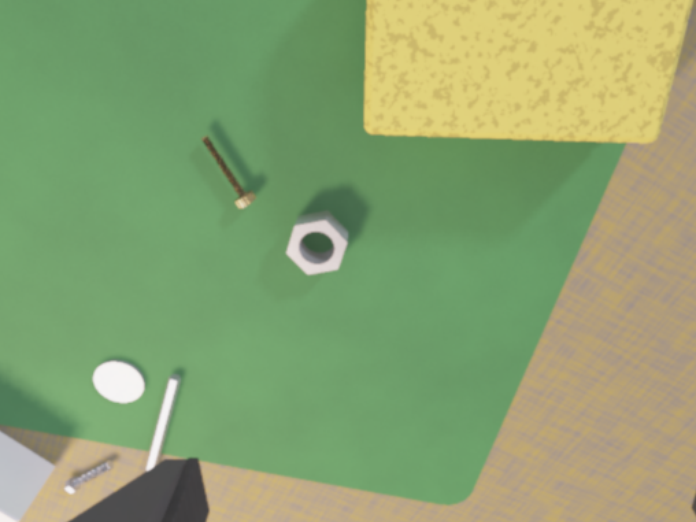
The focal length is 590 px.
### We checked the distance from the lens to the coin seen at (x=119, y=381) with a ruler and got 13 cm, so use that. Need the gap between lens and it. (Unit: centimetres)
13 cm.

